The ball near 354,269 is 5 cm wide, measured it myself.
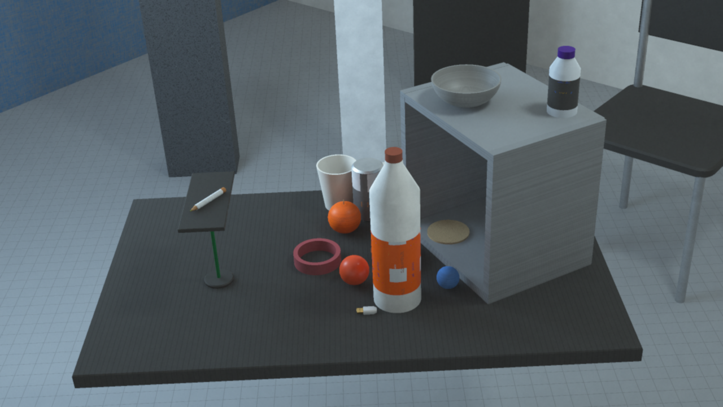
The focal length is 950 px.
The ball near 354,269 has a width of 5 cm.
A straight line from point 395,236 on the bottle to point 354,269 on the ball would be 15 cm long.
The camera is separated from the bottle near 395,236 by 152 cm.
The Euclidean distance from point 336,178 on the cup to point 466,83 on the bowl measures 33 cm.
